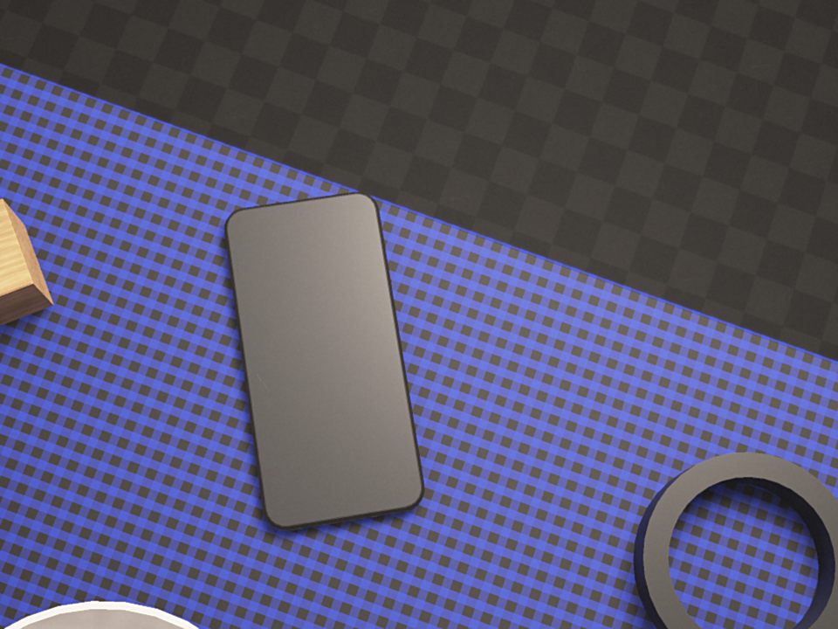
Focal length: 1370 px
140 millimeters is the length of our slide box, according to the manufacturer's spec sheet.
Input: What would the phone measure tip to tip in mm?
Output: roughly 156 millimeters
